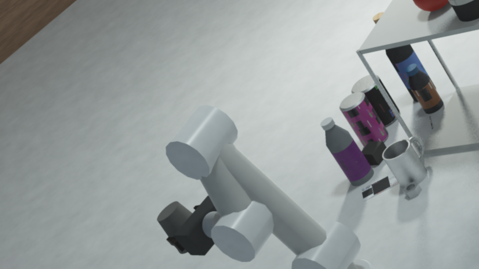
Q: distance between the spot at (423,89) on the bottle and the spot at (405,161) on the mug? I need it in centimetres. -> 27 cm
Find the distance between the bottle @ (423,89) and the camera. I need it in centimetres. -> 292 cm
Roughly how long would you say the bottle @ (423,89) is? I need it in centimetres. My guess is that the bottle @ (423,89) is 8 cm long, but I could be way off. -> 13 cm
